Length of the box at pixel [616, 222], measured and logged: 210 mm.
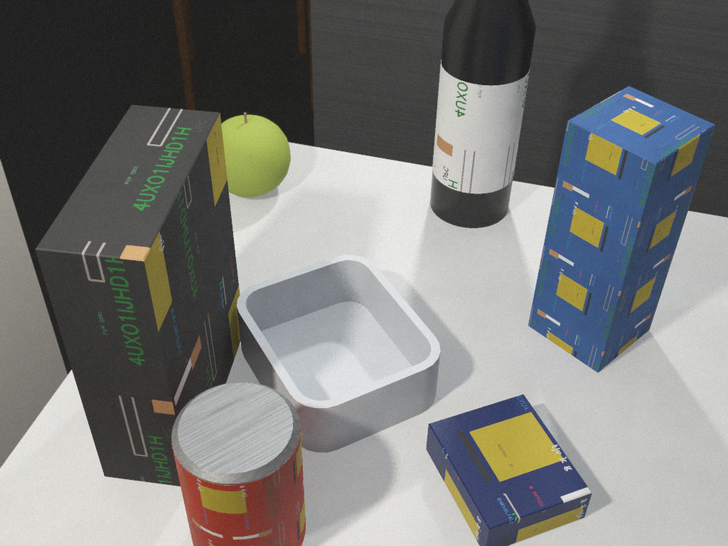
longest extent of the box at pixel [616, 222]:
210 mm
